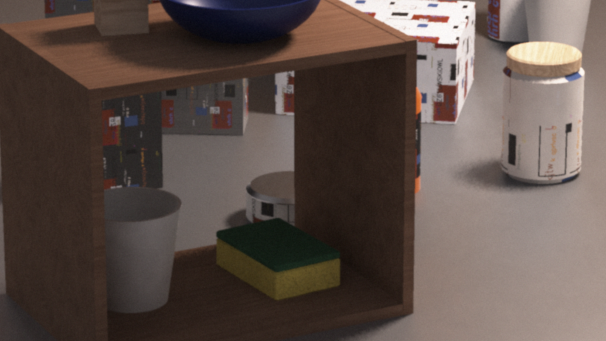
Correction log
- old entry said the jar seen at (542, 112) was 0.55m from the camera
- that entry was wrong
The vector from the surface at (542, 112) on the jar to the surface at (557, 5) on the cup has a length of 0.39m.
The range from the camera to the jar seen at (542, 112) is 2.57m.
